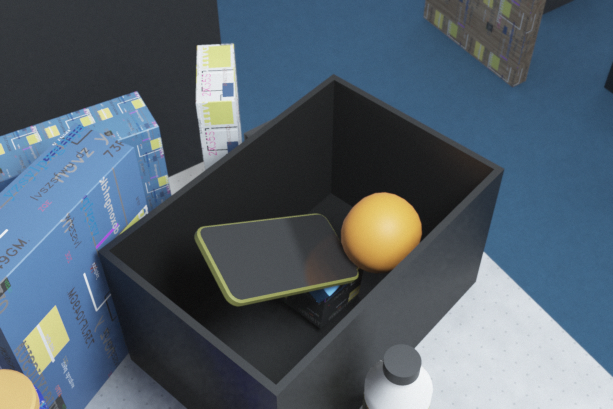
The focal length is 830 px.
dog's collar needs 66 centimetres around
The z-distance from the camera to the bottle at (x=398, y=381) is 65.2 centimetres.
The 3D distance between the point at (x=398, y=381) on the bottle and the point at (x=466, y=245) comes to 17.5 centimetres.
